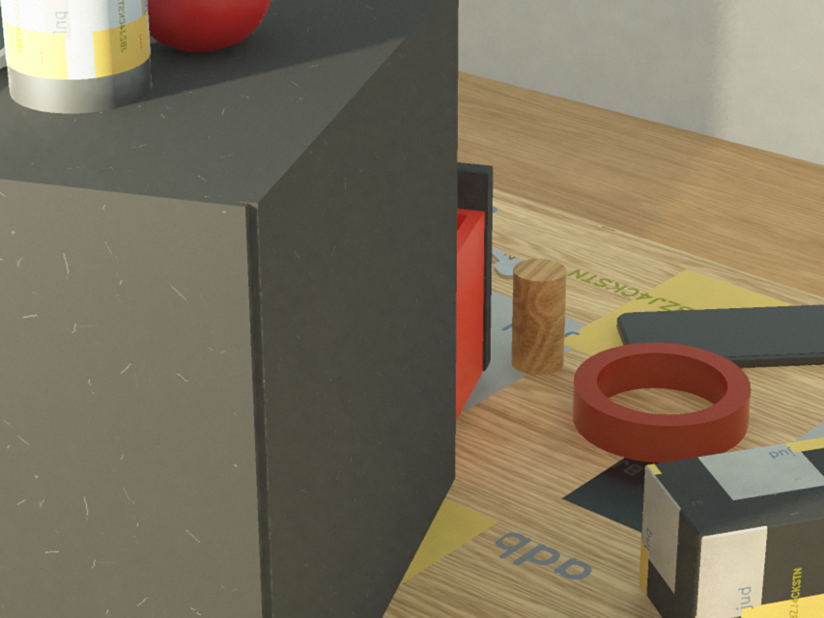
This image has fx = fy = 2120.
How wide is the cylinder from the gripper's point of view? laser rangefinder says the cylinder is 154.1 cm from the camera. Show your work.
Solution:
Depth = 154.1 cm (your figure)
Edge pixels: (512, 316), (564, 317)
Size in pixels = sqrt((564 - 512)^2 + (317 - 316)^2) = 52 px
Physical size = depth * size in pixels / focal length = 154.1 * 52 / 2120 = 3.8 cm
